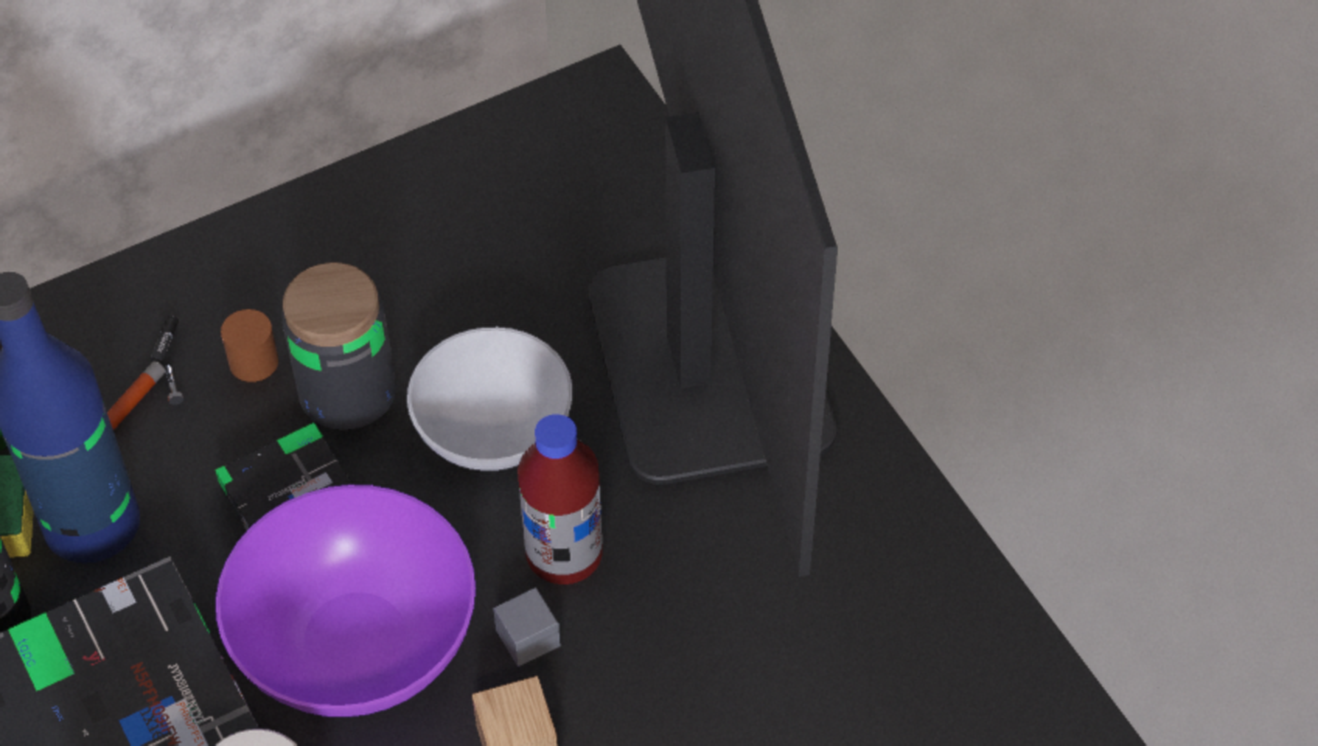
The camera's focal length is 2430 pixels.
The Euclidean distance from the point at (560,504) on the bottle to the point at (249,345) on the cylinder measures 0.33 m.
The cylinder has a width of 0.04 m.
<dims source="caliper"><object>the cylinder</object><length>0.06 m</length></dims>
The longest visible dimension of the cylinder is 0.06 m.
